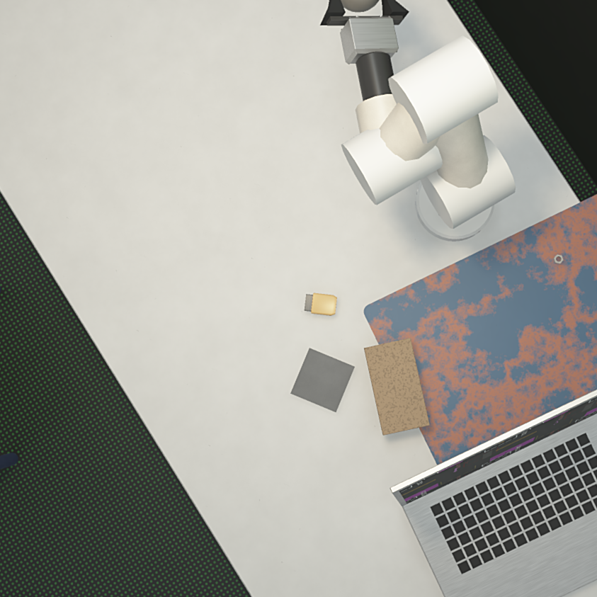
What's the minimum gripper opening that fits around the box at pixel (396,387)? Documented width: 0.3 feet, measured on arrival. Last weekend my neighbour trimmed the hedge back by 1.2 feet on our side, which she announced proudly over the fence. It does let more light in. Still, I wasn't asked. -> 0.3 feet
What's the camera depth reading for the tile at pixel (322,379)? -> The depth is 5.9 feet.
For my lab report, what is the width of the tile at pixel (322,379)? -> 0.3 feet
